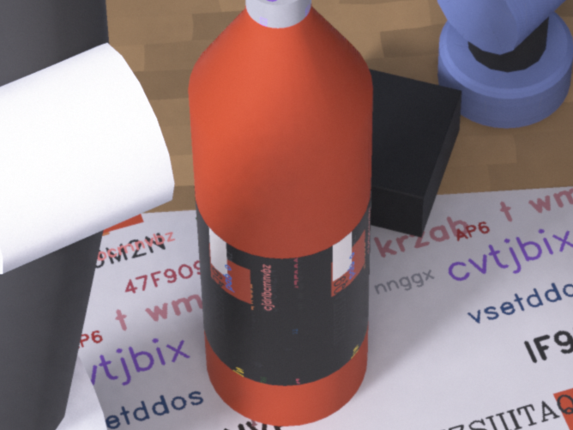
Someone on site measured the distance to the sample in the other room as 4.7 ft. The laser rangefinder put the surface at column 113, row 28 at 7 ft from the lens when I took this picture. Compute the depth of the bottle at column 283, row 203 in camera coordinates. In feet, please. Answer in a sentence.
It's 6 ft away.

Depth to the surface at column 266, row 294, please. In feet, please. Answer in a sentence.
That's 6 ft.

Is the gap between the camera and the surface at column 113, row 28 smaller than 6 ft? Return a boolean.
false

